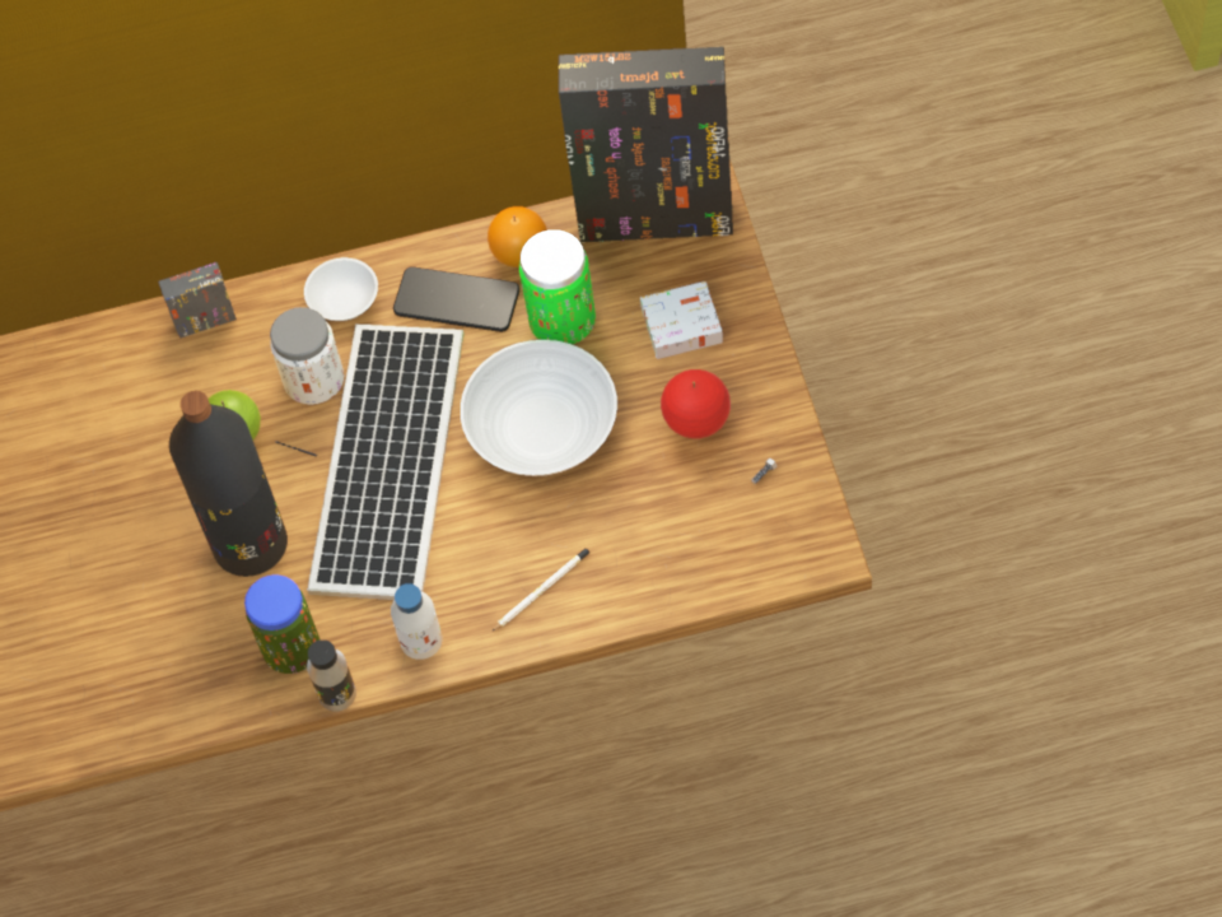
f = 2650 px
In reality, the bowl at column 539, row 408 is 0.18 meters wide.
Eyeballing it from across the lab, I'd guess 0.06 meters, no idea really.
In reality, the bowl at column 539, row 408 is 0.18 meters wide.
